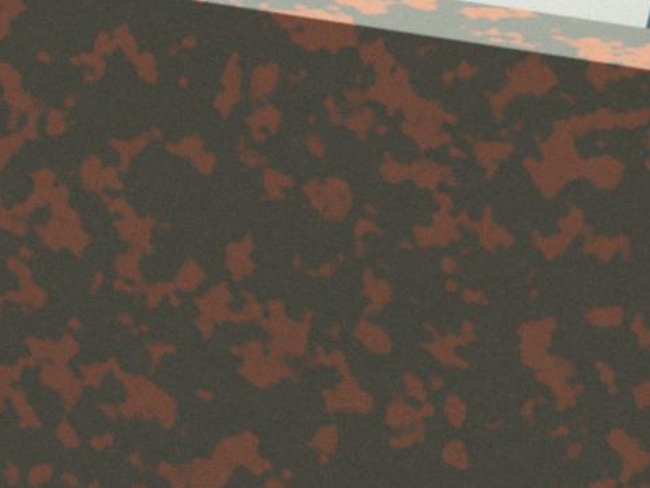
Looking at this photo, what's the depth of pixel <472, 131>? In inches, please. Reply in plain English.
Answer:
The camera is separated from pixel <472, 131> by 38.5 inches.
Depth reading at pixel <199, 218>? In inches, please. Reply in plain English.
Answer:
The distance from the camera to pixel <199, 218> is 39.5 inches.
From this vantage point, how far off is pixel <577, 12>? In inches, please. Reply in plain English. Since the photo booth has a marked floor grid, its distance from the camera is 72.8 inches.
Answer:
The z-distance from the camera to pixel <577, 12> is 72.8 inches.
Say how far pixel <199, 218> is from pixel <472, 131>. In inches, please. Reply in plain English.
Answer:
The vector from pixel <199, 218> to pixel <472, 131> has a length of 2.3 inches.
